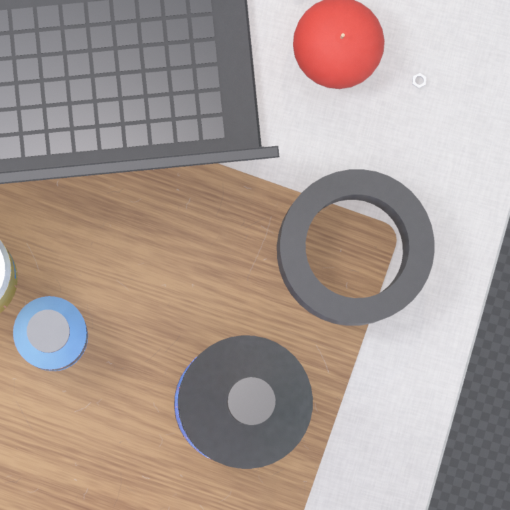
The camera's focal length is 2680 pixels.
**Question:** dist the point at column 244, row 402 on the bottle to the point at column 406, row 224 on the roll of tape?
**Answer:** 32 cm

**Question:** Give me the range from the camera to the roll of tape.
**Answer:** 196 cm

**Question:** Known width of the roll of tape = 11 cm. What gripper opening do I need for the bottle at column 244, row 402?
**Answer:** 9 cm

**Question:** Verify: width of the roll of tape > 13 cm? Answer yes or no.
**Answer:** no

